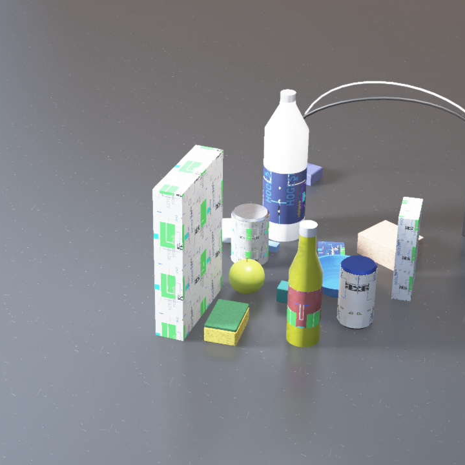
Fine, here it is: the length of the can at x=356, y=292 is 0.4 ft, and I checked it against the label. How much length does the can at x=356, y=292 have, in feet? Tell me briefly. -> The span of the can at x=356, y=292 along its longest direction is 0.4 ft.
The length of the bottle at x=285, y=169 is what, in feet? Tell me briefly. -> The longest visible dimension of the bottle at x=285, y=169 is 0.9 ft.
